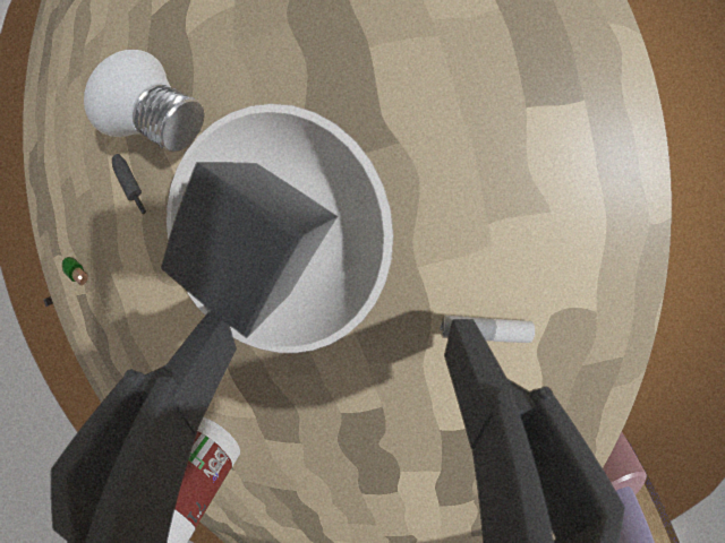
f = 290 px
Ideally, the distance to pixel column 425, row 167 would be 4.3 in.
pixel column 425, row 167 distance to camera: 4.5 in
